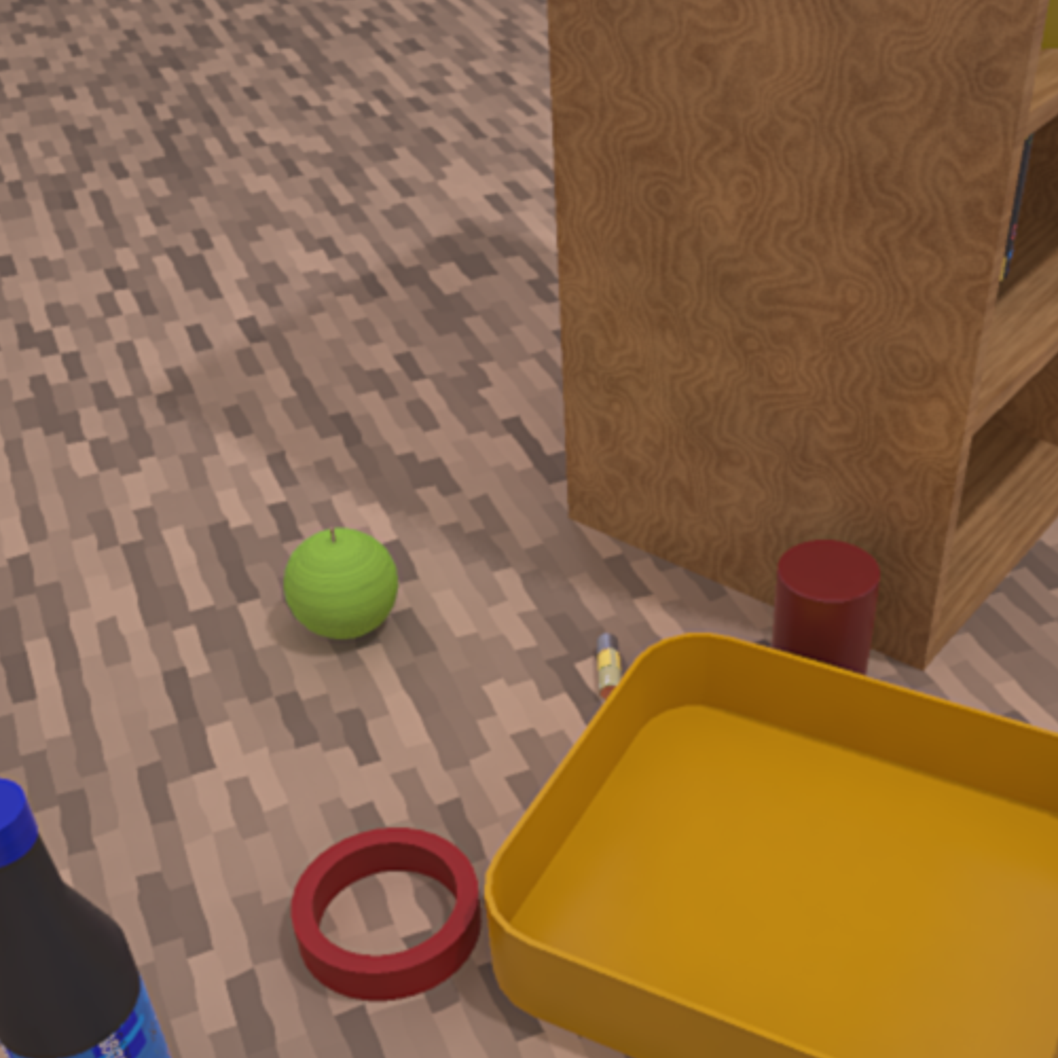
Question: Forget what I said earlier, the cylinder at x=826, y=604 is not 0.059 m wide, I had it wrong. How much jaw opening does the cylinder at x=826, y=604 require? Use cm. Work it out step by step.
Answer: Distance from the camera ≈ 84.5 cm
Edges: (775, 597), (875, 611)
Apparent span = √((875 - 775)² + (611 - 597)²) = 101 px
Focal length ≈ 1430 px
Physical span = distance from the camera × apparent span / focal length = 84.5 × 101 / 1430 = 6.0 cm
